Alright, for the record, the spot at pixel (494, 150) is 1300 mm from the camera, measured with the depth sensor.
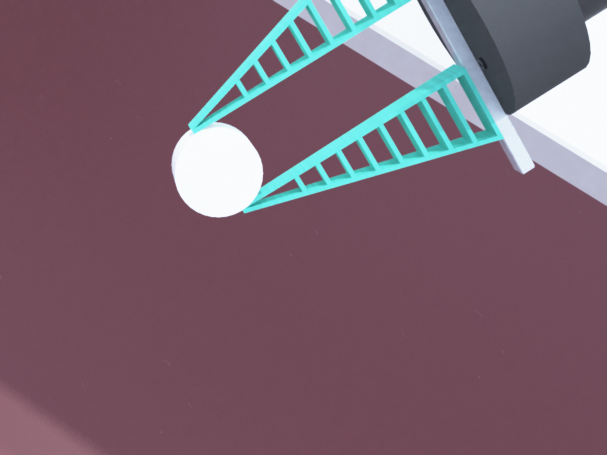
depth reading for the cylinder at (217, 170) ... 425 mm.
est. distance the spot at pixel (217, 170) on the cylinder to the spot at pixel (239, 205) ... 15 mm.
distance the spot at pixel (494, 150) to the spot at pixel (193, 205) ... 910 mm.
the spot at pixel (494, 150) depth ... 1300 mm.
